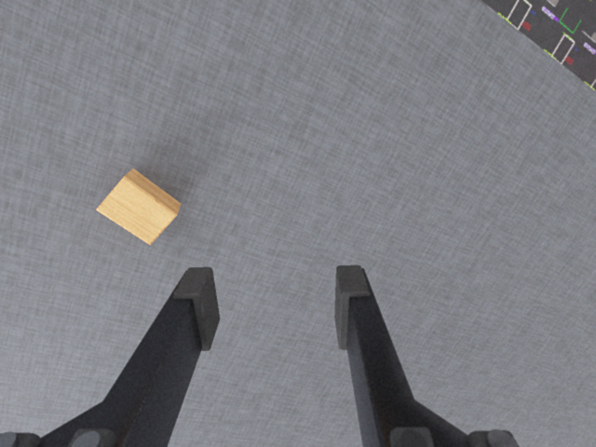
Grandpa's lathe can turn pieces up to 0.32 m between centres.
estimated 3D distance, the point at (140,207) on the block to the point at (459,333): 0.22 m
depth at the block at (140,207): 0.14 m
